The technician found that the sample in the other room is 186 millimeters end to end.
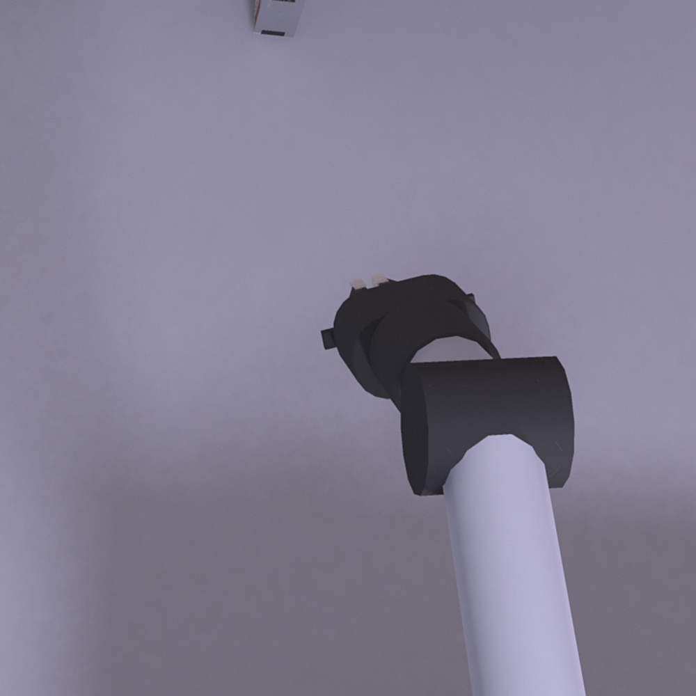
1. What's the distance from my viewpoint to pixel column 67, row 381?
approx. 2346 millimeters
